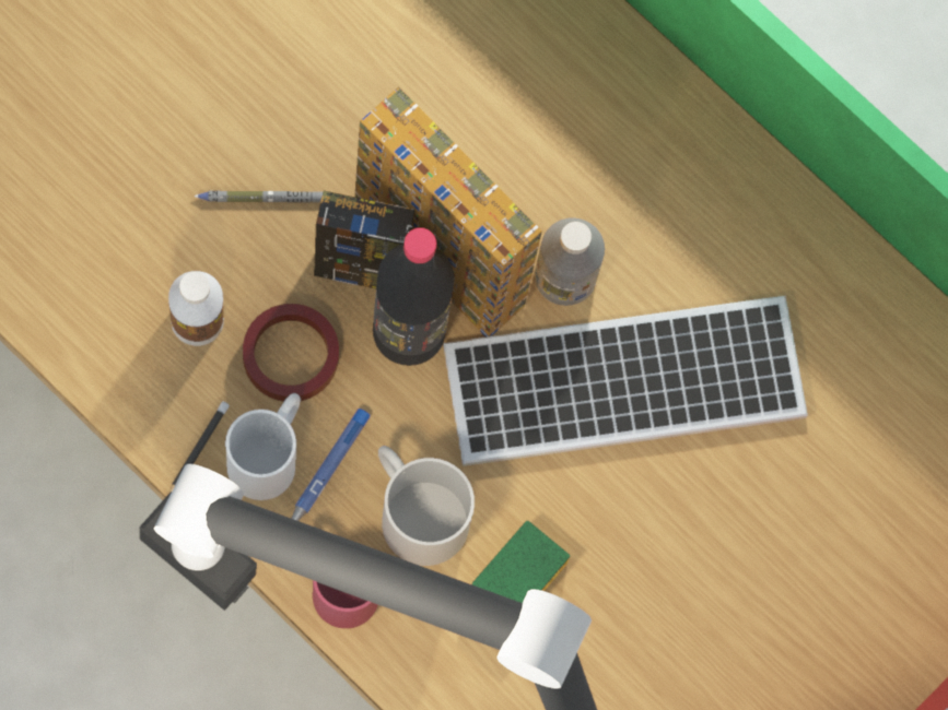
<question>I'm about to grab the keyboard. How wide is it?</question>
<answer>about 0.13 metres</answer>
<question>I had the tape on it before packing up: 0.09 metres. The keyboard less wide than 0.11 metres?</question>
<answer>yes</answer>
